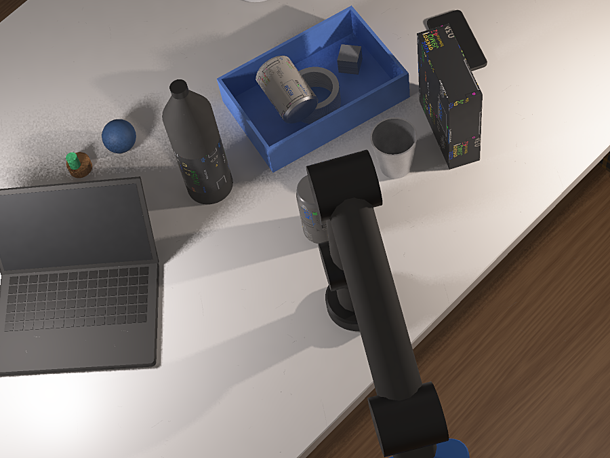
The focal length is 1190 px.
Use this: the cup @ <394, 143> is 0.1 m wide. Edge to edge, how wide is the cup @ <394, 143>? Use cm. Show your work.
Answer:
Real span = 10.0 cm (given)
Answer: 10.0 cm
